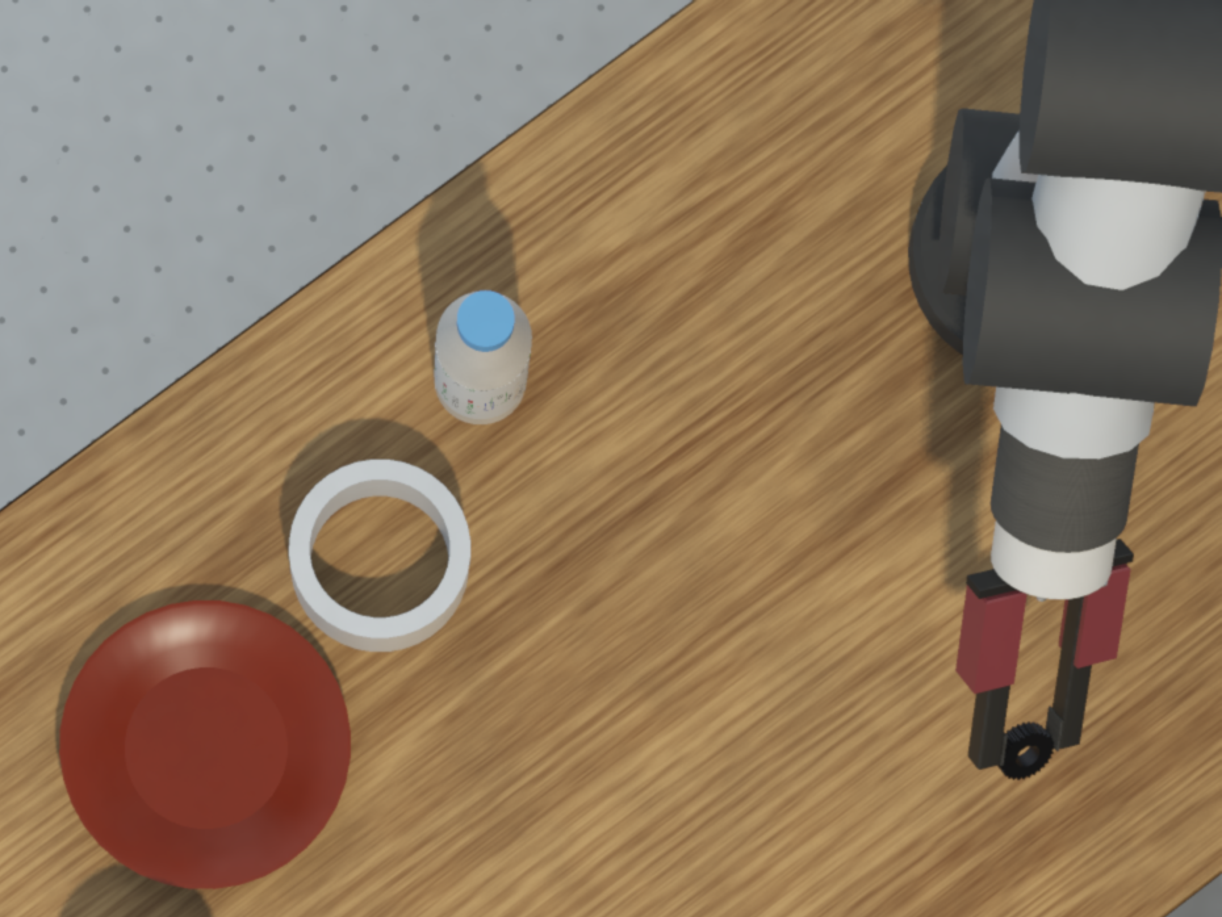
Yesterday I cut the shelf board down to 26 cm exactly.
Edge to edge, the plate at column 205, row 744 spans 16 cm.
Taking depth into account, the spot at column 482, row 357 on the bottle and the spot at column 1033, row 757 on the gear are 36 cm apart.
